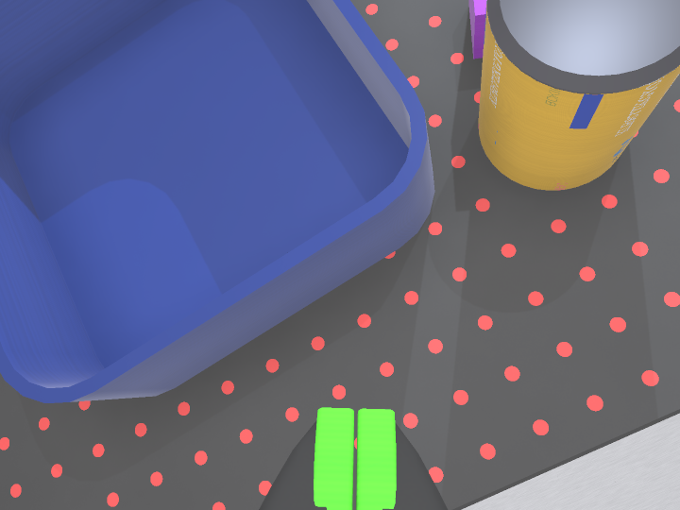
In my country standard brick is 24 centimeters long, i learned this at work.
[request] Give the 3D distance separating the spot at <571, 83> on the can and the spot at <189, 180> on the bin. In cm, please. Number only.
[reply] 22
